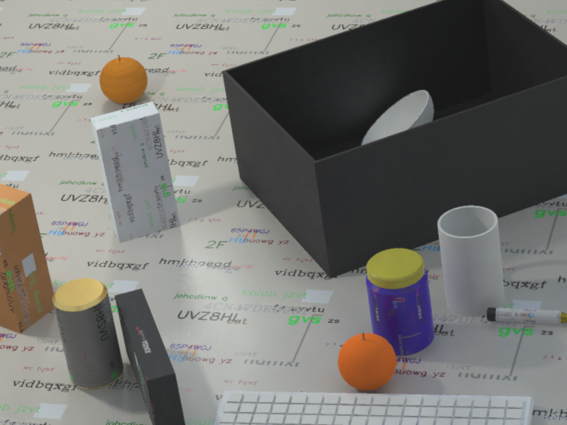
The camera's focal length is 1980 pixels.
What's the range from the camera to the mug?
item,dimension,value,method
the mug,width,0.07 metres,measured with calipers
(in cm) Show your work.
Physical size ≈ 7.0 cm (from the question)
Edge pixels: (442, 264), (500, 258)
Apparent size = sqrt((500 - 442)^2 + (264 - 258)^2) = 58 px
Distance = focal length * physical size / apparent size = 1980 * 7.0 / 58 = 239.0 cm
